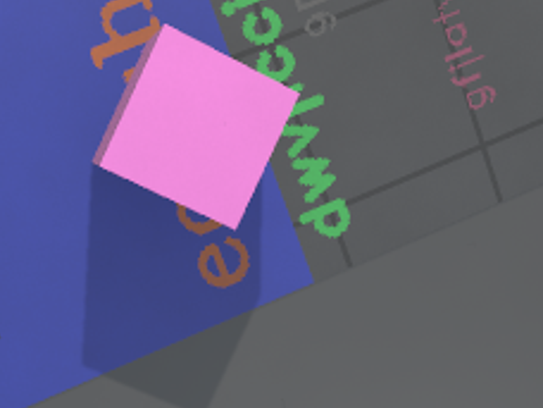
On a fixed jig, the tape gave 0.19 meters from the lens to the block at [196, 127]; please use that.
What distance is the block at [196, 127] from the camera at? It's 0.19 meters away.
